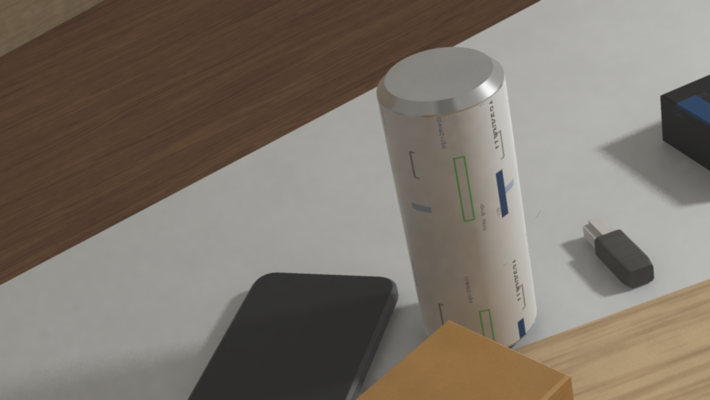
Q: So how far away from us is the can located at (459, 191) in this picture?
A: 19.5 inches
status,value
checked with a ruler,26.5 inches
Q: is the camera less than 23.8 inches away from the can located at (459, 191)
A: no
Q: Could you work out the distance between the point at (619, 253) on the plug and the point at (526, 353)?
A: 3.8 inches
